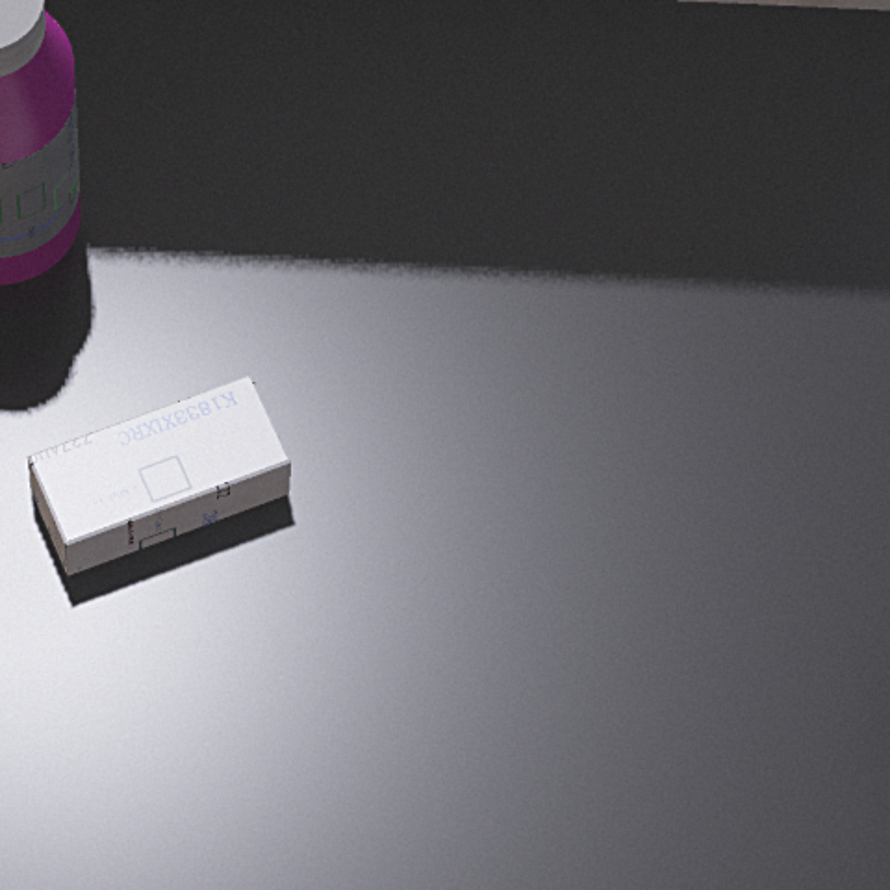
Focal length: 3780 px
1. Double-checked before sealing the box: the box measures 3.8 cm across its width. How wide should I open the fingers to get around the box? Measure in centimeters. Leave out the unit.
3.8
